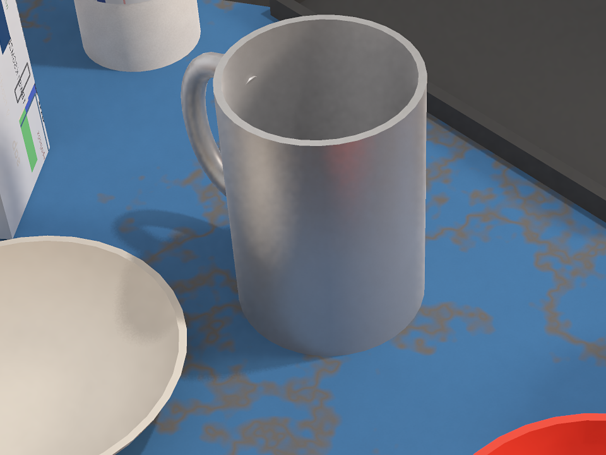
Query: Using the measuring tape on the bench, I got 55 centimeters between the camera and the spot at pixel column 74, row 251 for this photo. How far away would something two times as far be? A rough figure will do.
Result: 110 centimeters
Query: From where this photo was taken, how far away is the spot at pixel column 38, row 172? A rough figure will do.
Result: 62 centimeters
